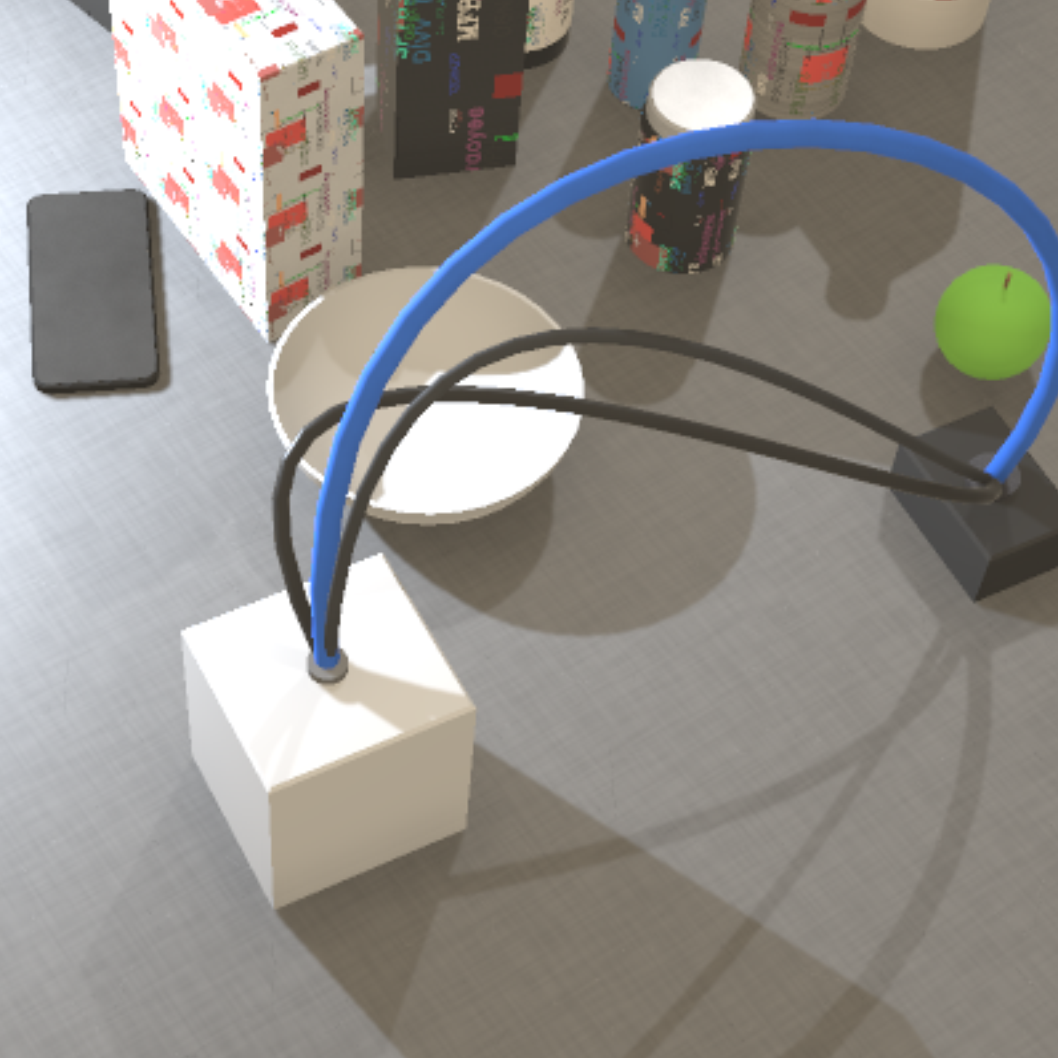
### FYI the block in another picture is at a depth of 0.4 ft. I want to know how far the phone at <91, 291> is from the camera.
4.8 ft

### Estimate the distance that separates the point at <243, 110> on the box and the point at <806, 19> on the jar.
1.2 ft

